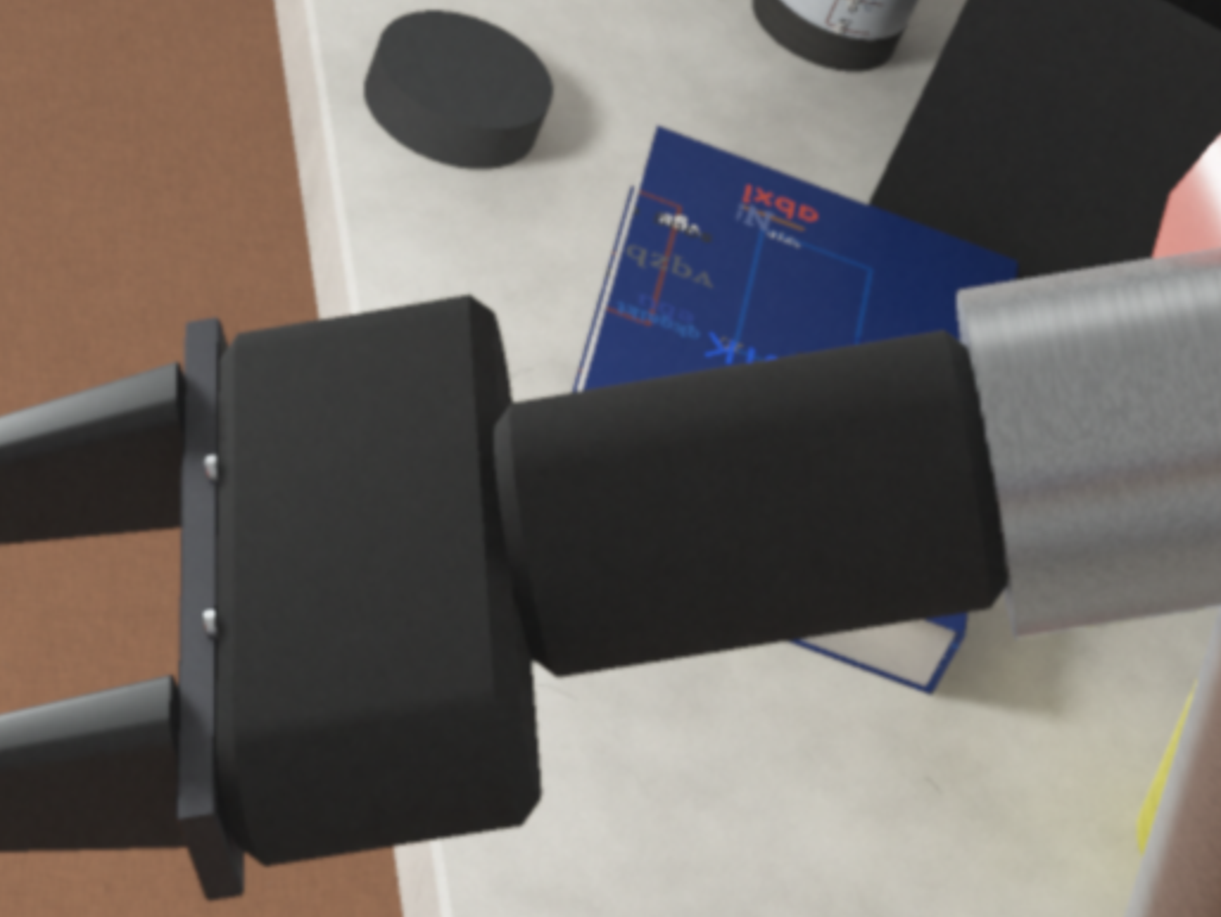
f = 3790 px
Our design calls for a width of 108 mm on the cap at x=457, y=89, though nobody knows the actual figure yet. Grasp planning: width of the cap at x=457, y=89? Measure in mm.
56 mm.
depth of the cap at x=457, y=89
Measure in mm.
1191 mm.
